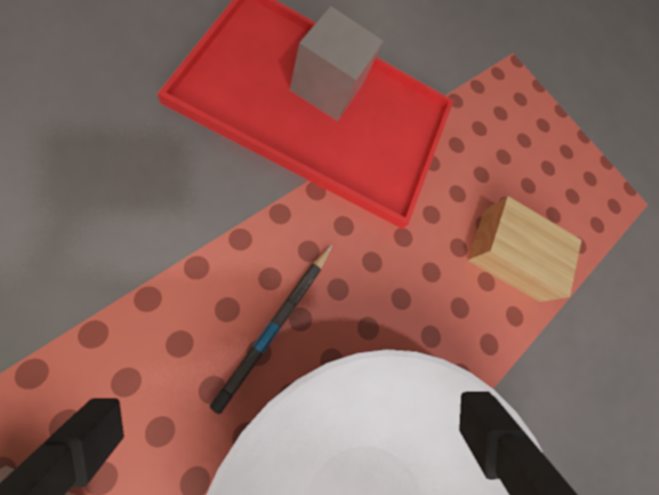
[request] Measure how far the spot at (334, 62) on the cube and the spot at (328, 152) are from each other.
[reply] about 6.3 centimeters
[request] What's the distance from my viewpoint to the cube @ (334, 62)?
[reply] about 24.3 centimeters
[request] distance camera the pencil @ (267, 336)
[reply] about 22 centimeters
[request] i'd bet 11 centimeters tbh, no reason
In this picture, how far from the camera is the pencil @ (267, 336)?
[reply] about 22 centimeters
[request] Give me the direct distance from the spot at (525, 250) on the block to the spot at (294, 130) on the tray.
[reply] about 19.9 centimeters
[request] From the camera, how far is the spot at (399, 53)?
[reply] about 33.1 centimeters
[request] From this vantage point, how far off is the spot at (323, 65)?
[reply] about 24.7 centimeters
